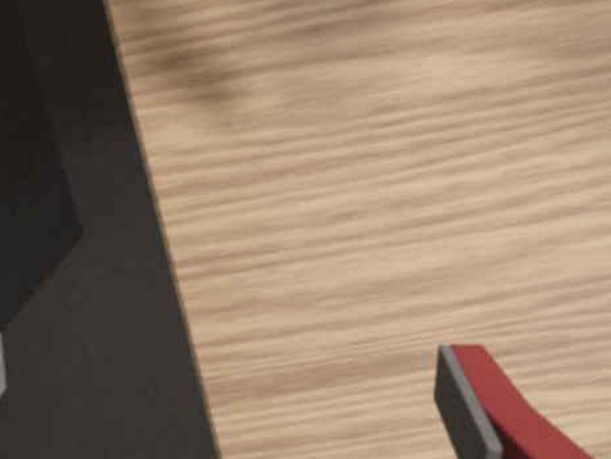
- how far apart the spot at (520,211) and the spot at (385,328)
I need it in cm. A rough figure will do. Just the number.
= 6
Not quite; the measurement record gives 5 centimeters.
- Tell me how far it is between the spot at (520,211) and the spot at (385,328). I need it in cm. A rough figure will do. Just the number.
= 5
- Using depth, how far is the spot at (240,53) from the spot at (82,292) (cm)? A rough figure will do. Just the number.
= 72
